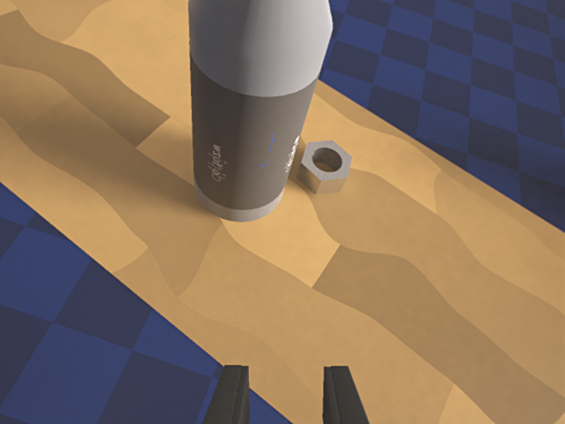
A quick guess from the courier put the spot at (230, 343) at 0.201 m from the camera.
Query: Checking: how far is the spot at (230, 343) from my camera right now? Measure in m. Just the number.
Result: 0.215
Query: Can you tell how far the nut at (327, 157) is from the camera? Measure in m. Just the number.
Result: 0.283
